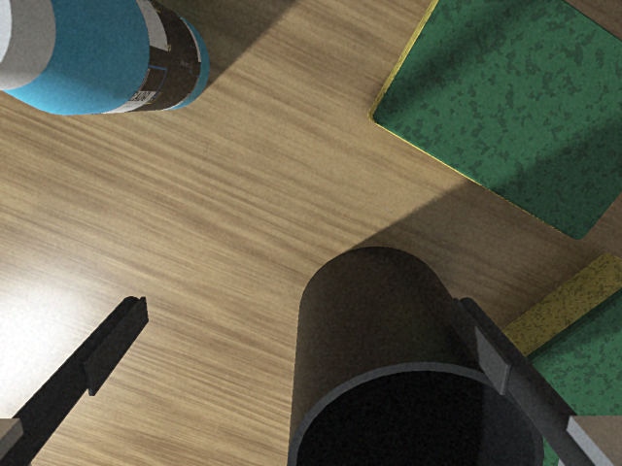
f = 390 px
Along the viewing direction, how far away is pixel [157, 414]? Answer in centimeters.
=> 24.9 centimeters, roughly.
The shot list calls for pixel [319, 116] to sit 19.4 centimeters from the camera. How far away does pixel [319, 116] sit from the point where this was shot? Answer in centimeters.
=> The camera is 19.1 centimeters from pixel [319, 116].
